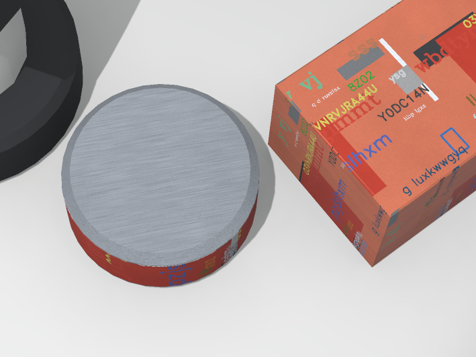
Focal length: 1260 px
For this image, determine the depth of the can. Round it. Approximately 53 cm.
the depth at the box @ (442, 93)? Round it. Approximately 53 cm.
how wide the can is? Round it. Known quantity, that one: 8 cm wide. 8 cm.
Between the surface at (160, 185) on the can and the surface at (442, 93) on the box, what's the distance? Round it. Approximately 12 cm.
